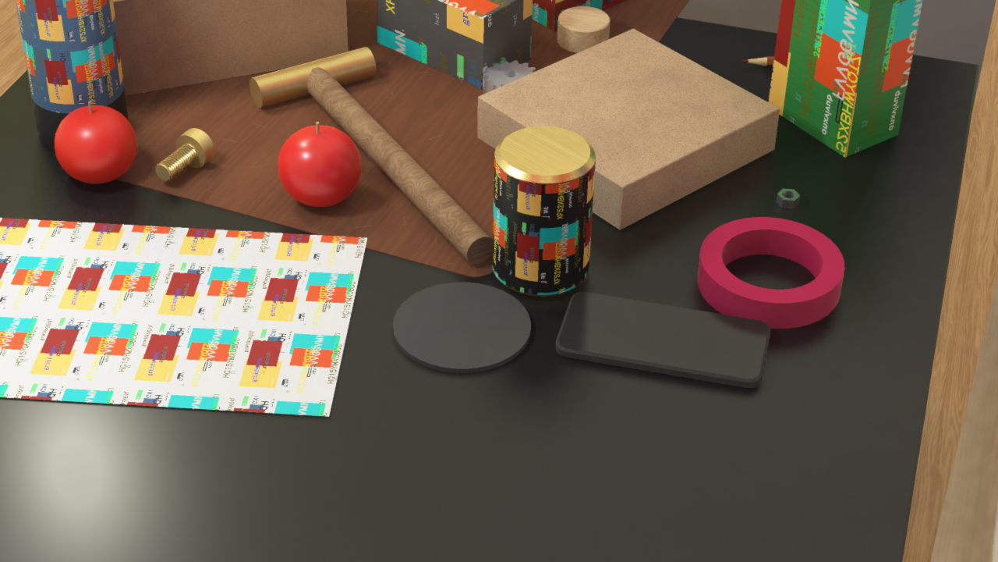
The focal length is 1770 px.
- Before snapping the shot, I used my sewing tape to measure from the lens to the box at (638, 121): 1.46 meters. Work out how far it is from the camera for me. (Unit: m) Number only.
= 1.46
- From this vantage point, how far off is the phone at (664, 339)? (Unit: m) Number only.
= 1.29
